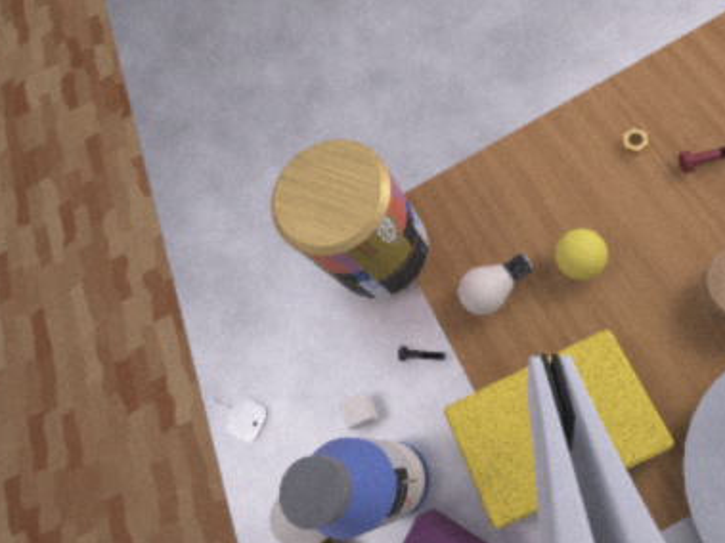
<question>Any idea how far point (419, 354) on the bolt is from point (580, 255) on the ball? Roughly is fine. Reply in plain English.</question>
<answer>The 3D distance between point (419, 354) on the bolt and point (580, 255) on the ball comes to 0.13 metres.</answer>
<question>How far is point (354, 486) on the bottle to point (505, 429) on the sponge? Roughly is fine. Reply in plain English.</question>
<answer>The straight-line distance between point (354, 486) on the bottle and point (505, 429) on the sponge is 0.11 metres.</answer>
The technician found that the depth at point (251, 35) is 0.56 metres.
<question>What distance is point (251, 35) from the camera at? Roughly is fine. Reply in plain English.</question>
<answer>The range from the camera to point (251, 35) is 0.56 metres.</answer>
